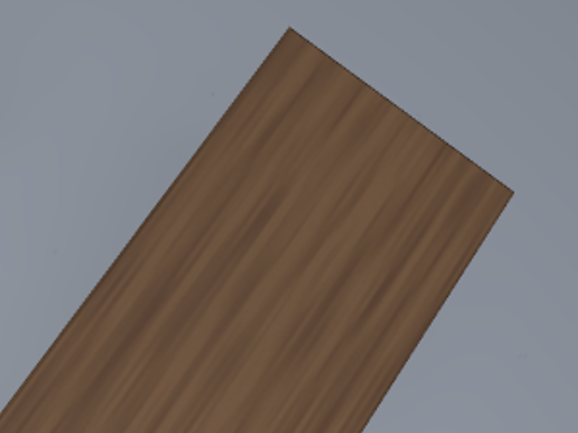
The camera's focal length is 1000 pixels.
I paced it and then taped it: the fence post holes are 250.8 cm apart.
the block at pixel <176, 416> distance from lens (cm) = 18.1
